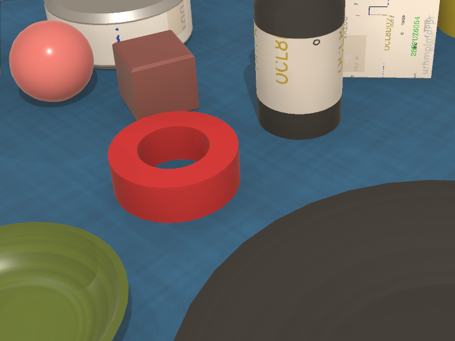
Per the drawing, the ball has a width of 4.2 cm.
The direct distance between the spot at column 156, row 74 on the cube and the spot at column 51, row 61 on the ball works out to 5.5 cm.
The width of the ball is 4.2 cm.
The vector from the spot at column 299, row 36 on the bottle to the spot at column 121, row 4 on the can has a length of 13.2 cm.
